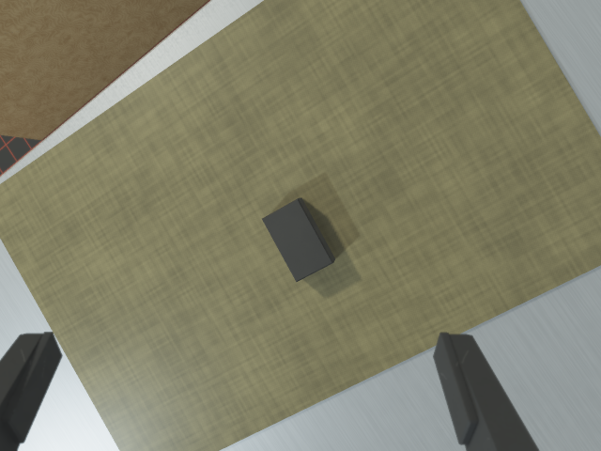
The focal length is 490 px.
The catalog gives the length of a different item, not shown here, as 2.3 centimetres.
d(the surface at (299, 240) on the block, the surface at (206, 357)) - 12.5 centimetres
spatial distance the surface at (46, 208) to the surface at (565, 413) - 42.2 centimetres
